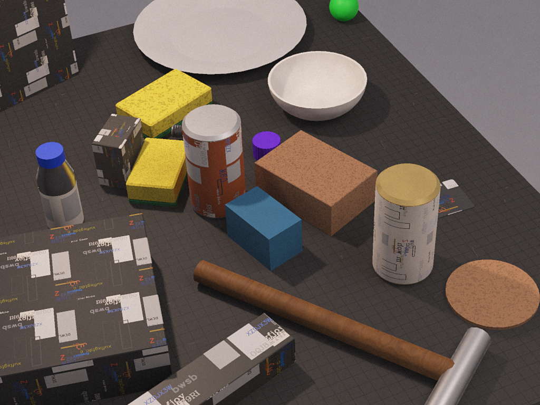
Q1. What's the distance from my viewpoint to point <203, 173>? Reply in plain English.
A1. The depth is 115.7cm.

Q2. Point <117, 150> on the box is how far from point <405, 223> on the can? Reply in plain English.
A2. 36.4cm or so.

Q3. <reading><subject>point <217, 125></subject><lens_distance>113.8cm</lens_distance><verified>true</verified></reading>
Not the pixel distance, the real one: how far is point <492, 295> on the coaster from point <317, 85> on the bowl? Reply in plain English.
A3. I get 42.4cm.

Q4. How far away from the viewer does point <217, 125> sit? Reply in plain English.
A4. Depth: 113.8cm.

